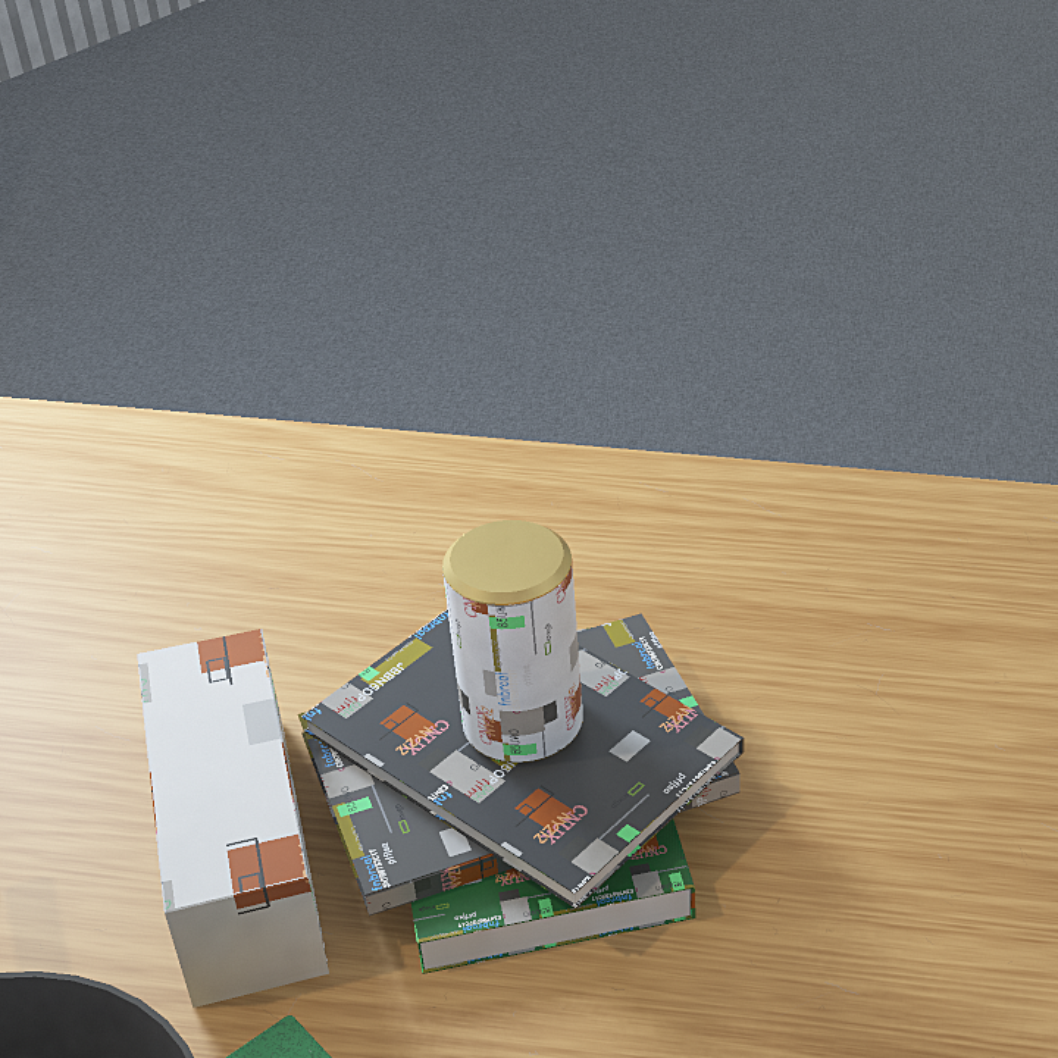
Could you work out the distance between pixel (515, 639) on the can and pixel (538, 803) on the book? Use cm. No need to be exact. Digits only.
10
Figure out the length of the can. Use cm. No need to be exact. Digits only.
13
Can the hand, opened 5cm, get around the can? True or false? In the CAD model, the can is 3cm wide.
True.
